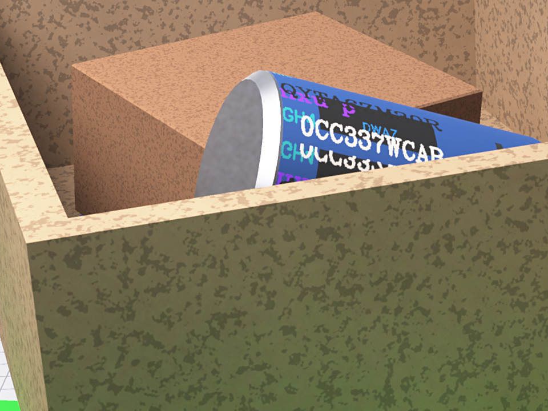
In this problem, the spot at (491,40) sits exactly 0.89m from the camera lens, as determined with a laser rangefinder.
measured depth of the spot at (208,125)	0.632m.
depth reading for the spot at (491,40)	0.89m.
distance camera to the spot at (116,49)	0.861m.
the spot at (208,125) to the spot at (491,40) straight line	0.3m.
